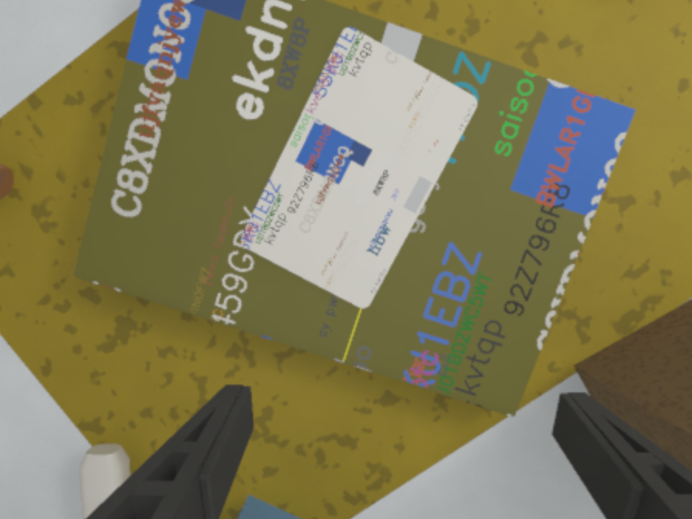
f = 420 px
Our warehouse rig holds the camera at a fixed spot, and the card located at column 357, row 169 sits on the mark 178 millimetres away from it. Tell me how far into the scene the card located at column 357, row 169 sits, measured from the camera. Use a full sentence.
Seen from the camera, the card located at column 357, row 169 lies at a depth of 178 millimetres.
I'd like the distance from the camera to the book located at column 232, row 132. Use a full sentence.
The distance between the lens and the book located at column 232, row 132 is 180 millimetres.
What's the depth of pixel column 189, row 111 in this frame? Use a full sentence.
The distance from the camera to pixel column 189, row 111 is 180 millimetres.
